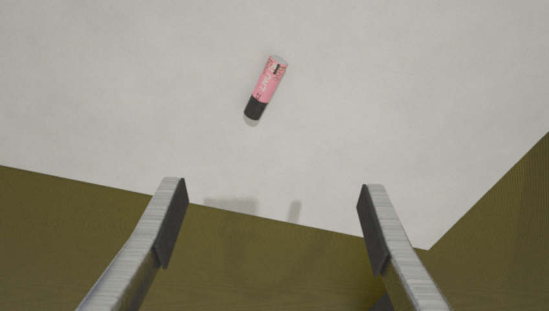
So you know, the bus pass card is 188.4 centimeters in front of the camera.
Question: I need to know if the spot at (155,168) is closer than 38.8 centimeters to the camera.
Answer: Yep

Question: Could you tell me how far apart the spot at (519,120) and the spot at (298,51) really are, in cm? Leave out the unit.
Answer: 19.3

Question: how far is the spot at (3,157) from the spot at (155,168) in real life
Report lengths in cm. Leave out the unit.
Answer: 14.1

